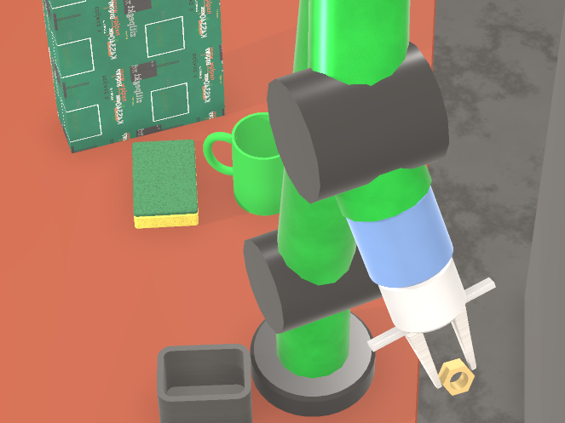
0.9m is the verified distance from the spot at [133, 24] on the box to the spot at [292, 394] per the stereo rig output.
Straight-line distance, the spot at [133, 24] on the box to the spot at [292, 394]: 0.9m.
